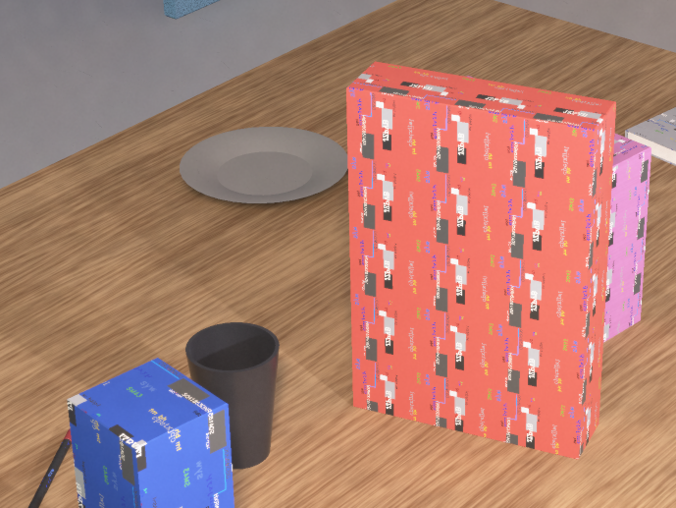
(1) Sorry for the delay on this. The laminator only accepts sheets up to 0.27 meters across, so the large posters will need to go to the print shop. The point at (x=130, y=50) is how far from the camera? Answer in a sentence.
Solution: I'd say 3.92 meters.
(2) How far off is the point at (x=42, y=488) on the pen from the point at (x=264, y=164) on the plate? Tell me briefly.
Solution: 0.57 meters
